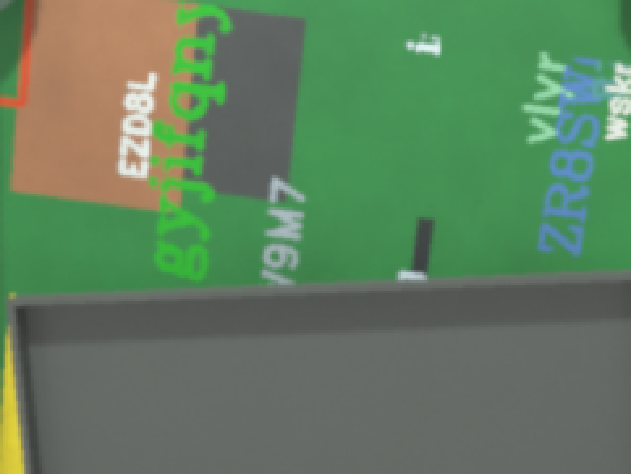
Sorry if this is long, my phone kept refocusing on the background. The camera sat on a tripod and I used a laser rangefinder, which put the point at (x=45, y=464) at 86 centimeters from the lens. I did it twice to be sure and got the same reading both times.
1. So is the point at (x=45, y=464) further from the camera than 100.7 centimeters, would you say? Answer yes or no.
no
